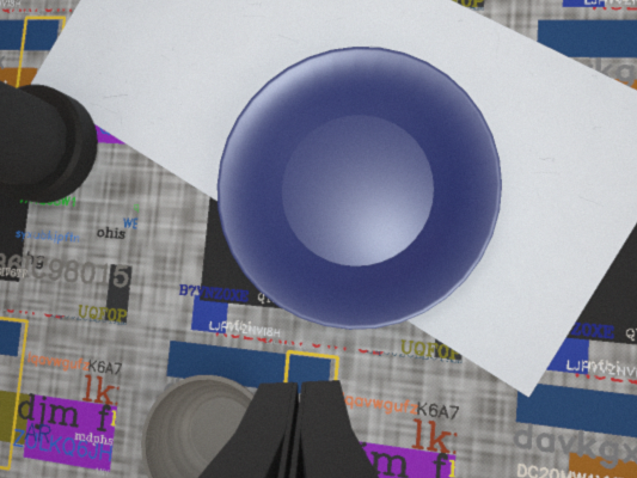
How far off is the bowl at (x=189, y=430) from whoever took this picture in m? 0.33
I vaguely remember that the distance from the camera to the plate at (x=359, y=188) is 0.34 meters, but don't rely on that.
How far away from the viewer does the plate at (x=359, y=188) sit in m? 0.32
